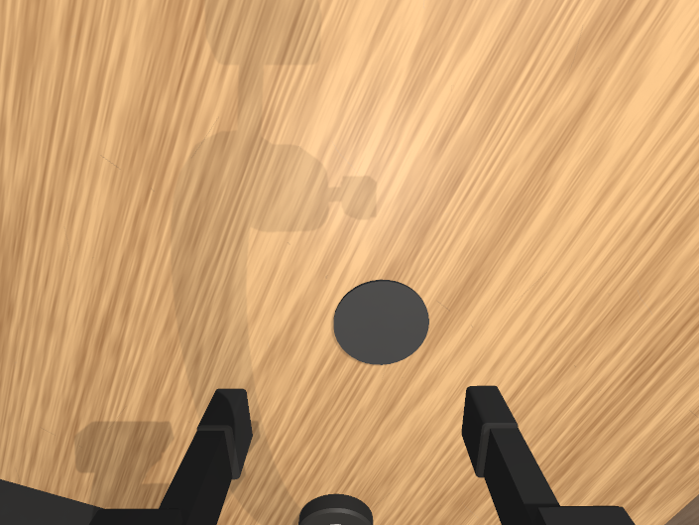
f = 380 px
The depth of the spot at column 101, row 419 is 40 cm.
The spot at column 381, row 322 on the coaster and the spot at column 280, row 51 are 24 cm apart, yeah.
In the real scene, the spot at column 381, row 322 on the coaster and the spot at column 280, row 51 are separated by 24 cm, point to point.
